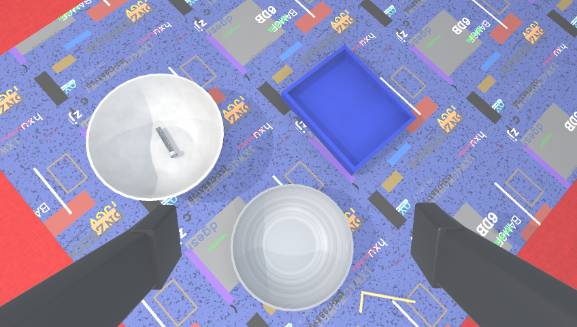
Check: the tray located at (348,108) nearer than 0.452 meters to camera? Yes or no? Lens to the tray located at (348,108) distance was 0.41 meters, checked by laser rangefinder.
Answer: yes
